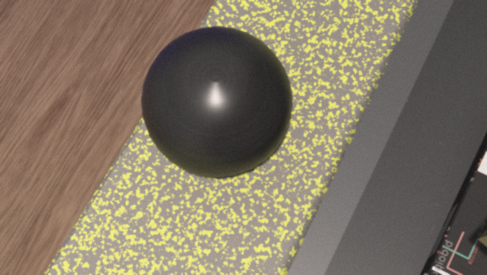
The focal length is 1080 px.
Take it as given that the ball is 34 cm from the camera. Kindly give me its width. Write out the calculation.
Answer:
Depth ≈ 34.0 cm (given)
Opposite edges: (163, 48), (269, 154)
Size in pixels = √((269 − 163)² + (154 − 48)²) = 150 px
Actual size = depth × size in pixels / focal length = 34.0 × 150 / 1080 = 4.7 cm
